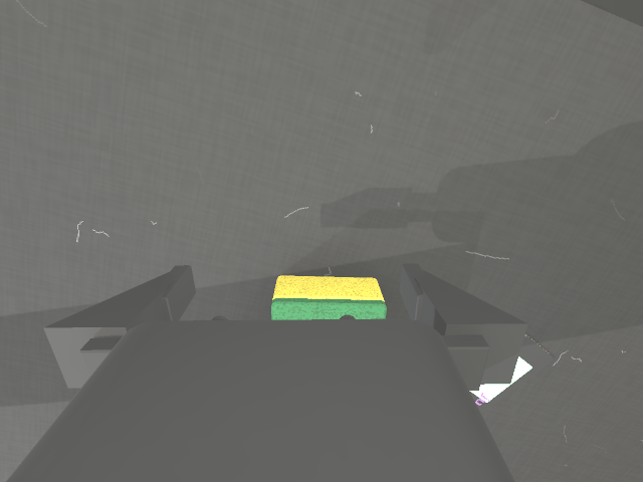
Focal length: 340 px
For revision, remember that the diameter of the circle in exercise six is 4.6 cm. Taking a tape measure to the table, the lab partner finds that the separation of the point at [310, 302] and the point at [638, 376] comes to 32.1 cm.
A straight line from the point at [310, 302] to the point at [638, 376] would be 32.1 cm long.
